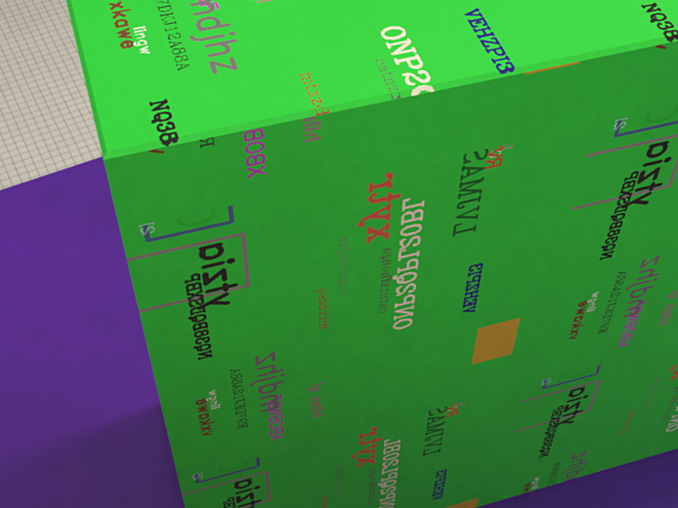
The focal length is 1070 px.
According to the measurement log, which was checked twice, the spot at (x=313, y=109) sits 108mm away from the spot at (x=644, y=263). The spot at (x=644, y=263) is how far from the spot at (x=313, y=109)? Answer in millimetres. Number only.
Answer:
108
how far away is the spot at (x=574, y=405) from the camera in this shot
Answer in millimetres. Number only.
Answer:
302
